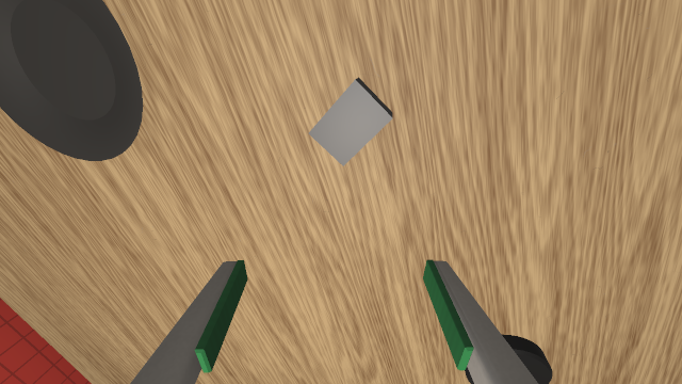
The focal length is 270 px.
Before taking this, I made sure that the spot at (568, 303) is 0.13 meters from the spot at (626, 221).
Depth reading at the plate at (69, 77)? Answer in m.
~0.322 meters
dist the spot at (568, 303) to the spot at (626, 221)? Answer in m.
0.13 meters
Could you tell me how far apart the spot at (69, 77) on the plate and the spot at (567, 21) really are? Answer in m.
~0.528 meters
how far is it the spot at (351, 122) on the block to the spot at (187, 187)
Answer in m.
~0.258 meters
